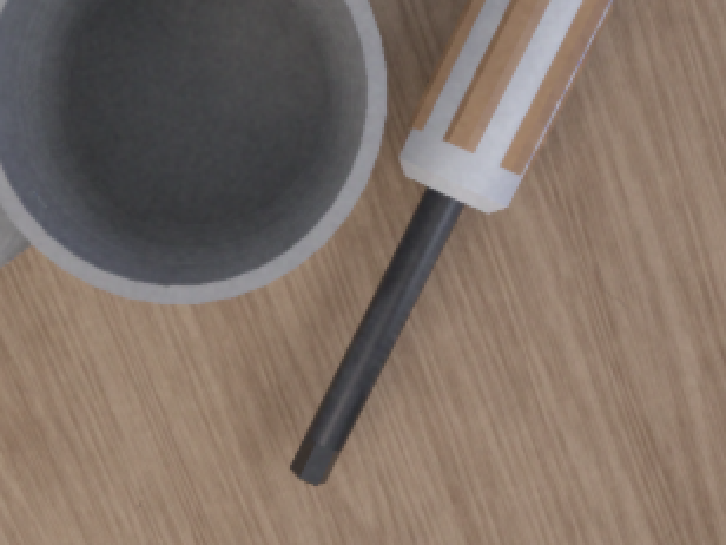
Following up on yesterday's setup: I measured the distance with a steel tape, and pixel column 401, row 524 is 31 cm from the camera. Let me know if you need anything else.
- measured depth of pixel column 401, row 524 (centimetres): 31
